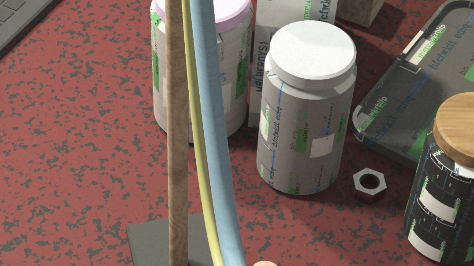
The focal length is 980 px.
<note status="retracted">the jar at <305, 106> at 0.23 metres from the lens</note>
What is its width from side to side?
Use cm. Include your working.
Distance from the camera ≈ 75.3 cm
Edge pixels: (261, 102), (349, 112)
Size in the image = sqrt((349 - 261)^2 + (112 - 102)^2) = 89 px
Physical size = distance from the camera * size in the image / focal length = 75.3 * 89 / 980 = 6.8 cm
